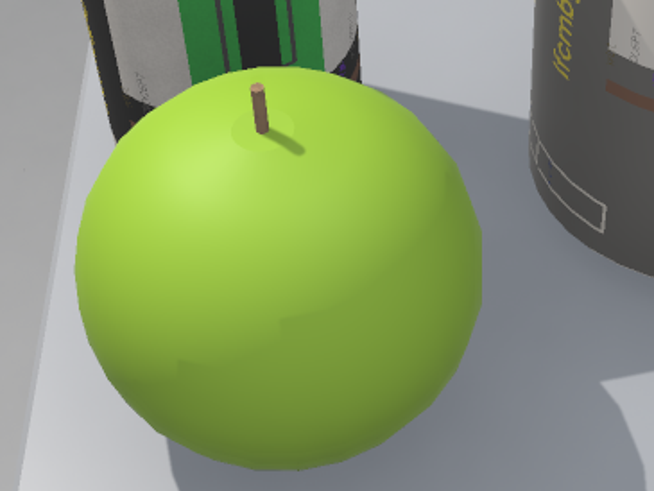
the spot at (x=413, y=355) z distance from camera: 28.4 cm
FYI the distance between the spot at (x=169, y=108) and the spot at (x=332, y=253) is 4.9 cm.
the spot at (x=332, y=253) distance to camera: 27.2 cm
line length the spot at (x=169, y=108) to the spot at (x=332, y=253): 4.9 cm
